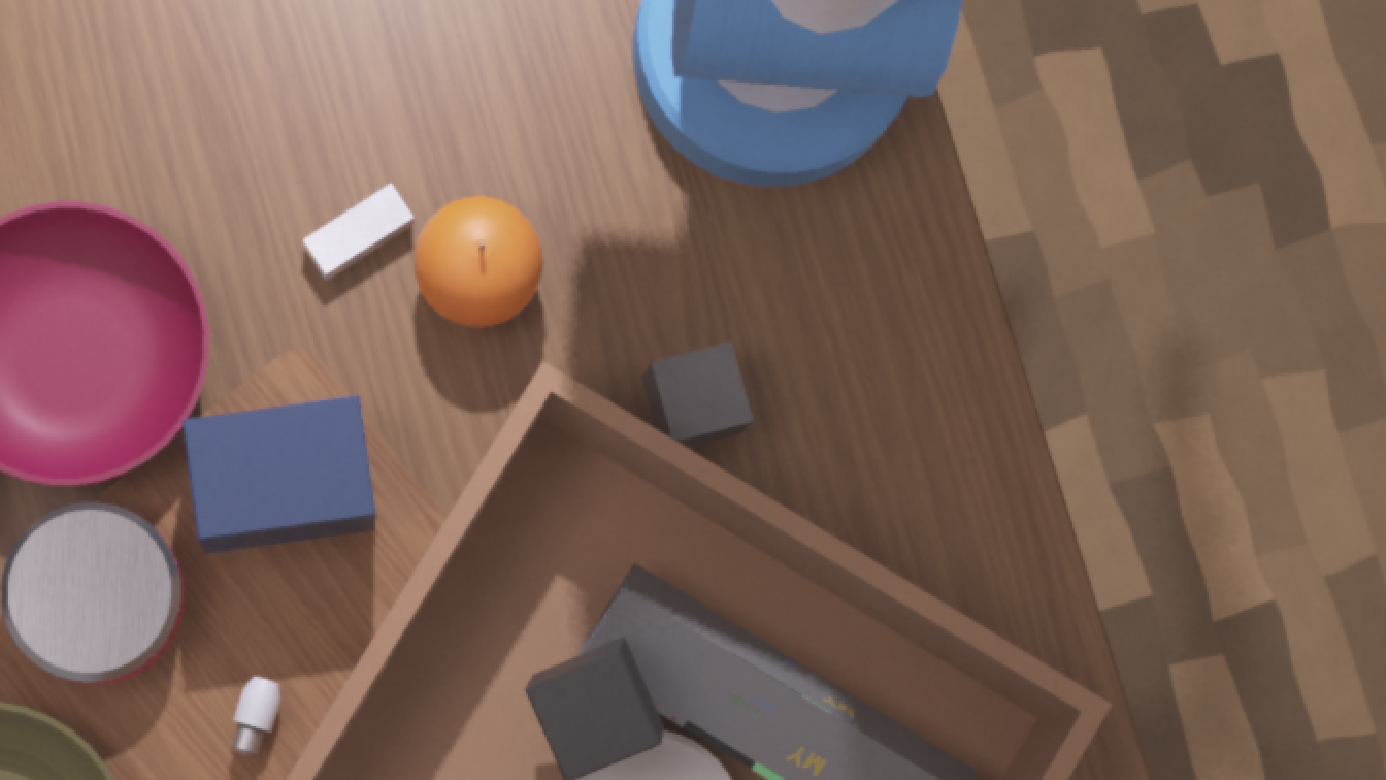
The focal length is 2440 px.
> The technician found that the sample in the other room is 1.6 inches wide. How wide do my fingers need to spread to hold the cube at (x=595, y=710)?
That'd be about 2 inches.
